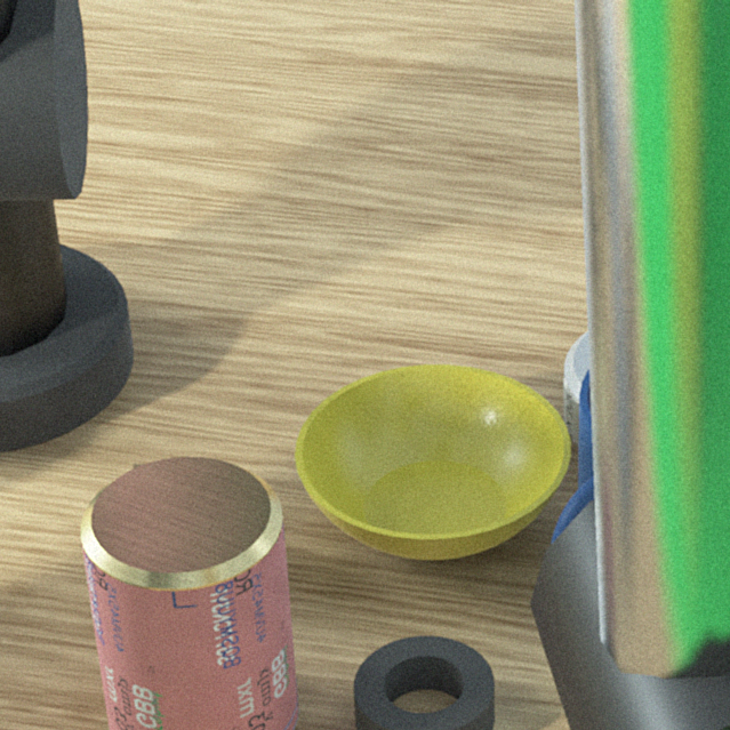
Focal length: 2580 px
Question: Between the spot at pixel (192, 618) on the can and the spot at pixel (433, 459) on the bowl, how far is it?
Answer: 228 millimetres.

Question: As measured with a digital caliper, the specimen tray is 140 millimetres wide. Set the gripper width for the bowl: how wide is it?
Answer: 116 millimetres.

